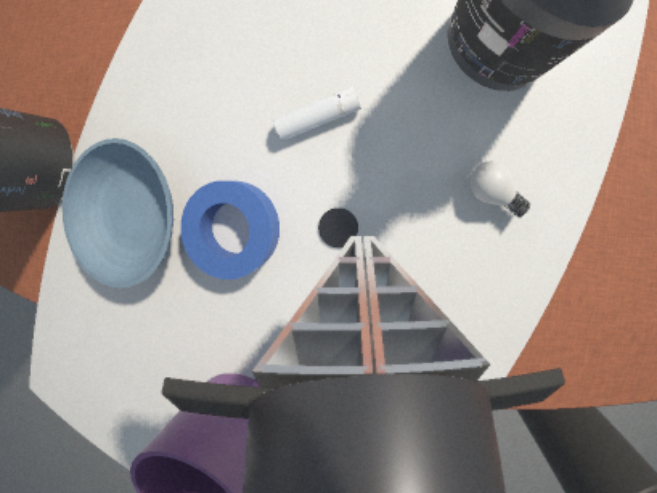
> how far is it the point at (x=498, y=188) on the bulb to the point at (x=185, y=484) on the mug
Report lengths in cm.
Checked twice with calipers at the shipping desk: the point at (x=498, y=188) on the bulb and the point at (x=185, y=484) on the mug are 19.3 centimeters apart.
19.3 centimeters
